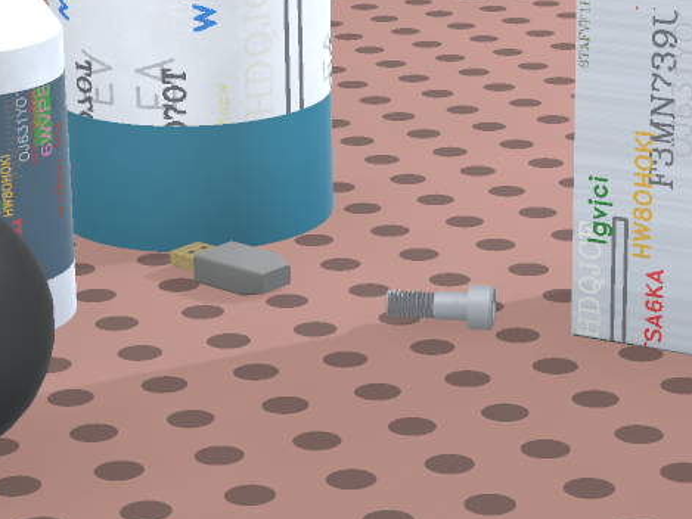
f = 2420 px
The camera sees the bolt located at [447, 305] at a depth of 26.3 in.
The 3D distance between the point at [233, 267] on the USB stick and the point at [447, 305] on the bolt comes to 2.7 in.
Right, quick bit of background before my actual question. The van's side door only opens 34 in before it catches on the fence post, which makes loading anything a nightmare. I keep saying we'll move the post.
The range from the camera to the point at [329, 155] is 30.2 in.
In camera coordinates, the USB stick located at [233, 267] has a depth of 27.5 in.
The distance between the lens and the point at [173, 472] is 22.9 in.
